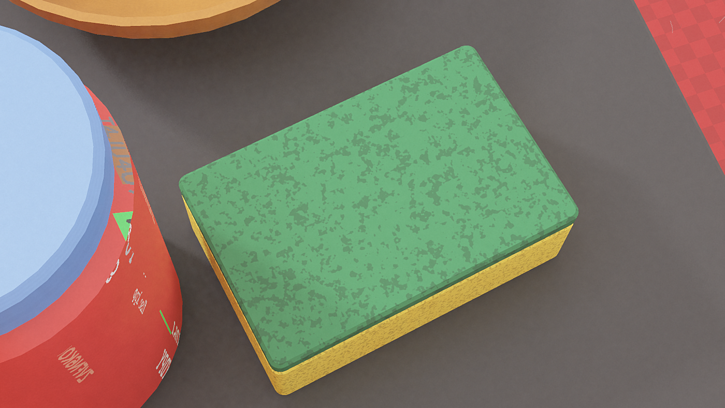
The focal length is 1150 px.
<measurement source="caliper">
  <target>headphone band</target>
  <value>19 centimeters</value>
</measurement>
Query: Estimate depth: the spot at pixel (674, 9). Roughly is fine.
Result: In camera coordinates, the spot at pixel (674, 9) has a depth of 133 centimeters.
